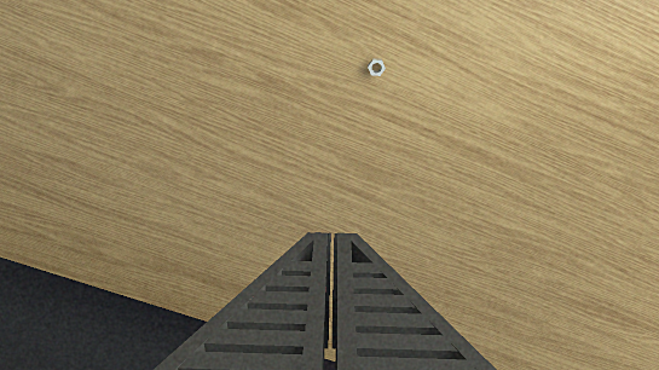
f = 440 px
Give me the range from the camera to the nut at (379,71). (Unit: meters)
0.364 m
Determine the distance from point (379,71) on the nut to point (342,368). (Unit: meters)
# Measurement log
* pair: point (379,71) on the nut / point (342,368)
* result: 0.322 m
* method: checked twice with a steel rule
0.322 m
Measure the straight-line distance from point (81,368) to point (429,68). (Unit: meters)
0.572 m
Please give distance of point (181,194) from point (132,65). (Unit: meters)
0.129 m
